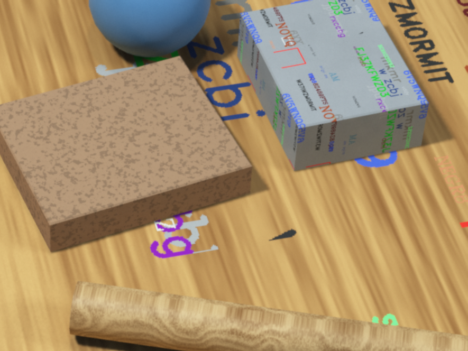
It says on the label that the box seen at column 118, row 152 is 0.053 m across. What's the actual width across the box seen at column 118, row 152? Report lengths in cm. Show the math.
Real size = 5.3 cm (as stated)
So the width is 5.3 cm.
